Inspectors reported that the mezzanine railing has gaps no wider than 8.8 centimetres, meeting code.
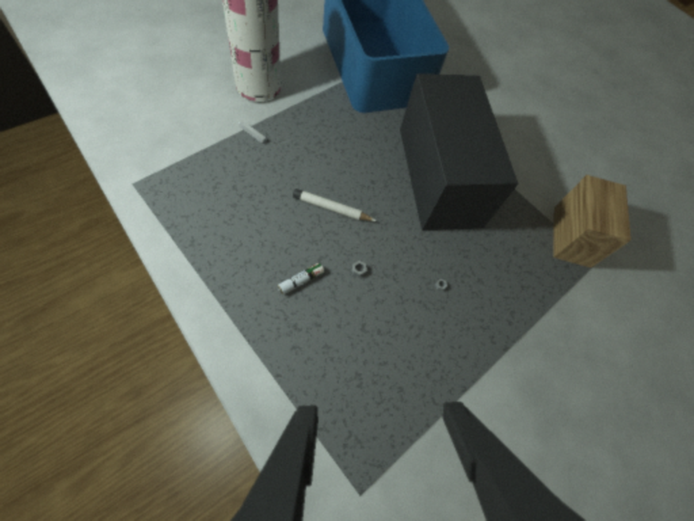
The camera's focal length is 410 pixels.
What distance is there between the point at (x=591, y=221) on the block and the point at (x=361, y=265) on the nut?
22 centimetres
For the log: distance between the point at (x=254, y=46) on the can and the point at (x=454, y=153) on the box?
23.1 centimetres
